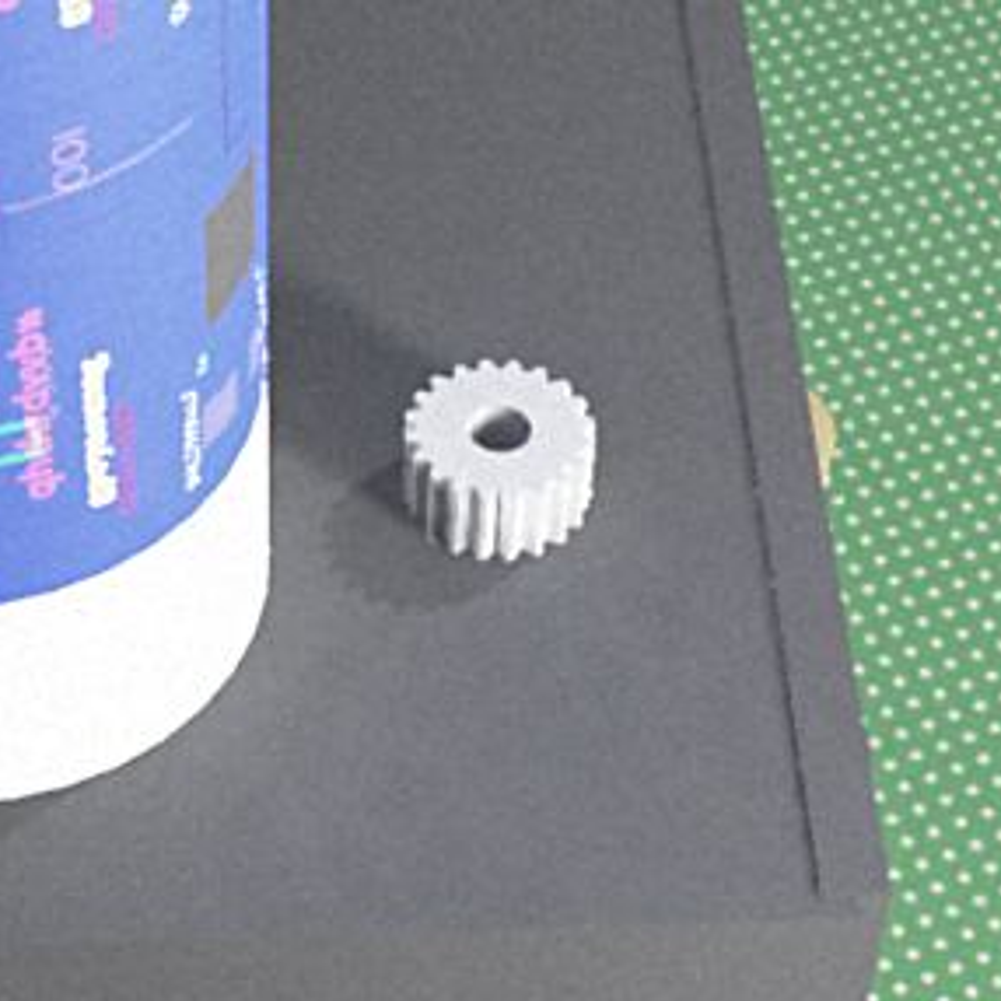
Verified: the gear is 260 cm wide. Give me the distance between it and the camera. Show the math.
260 cm can't be right, so I'll go by the picture.
True size ≈ 2.7 cm
Opposite edges: (404, 460), (589, 460)
Apparent size = 589 − 404 = 185 px
Focal length ≈ 3720 px
Distance from the camera = focal length × true size ÷ apparent size = 3720 × 2.7 ÷ 185 = 54.3 cm
